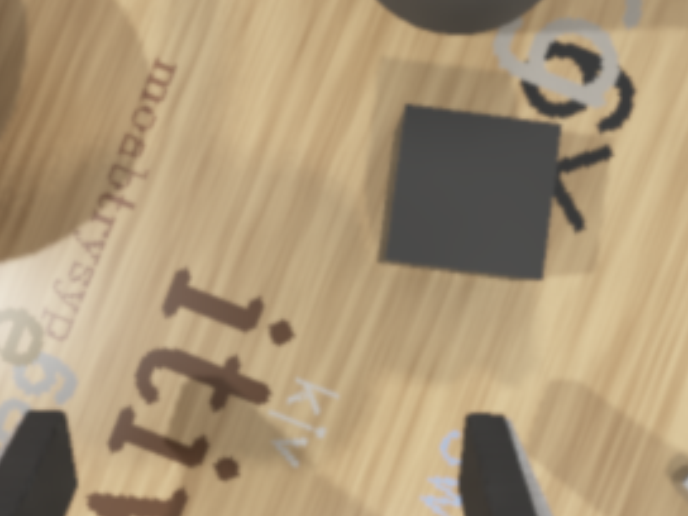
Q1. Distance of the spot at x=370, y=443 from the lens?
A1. 17.5 centimetres

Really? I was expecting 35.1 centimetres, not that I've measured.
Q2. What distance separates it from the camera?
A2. 17.5 centimetres

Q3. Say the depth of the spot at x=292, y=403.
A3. 17.5 centimetres

